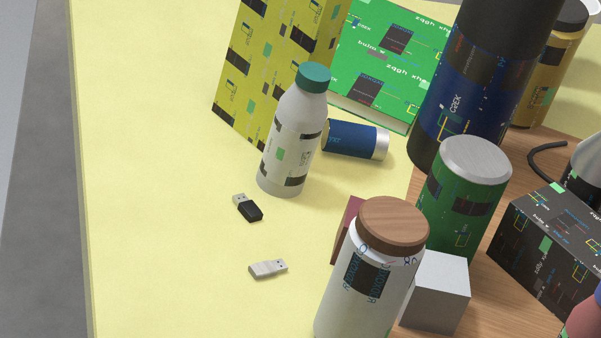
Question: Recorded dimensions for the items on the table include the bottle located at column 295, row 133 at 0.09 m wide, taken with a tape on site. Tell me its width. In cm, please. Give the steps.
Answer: True size = 9.0 cm (from the question)
Answer: 9.0 cm
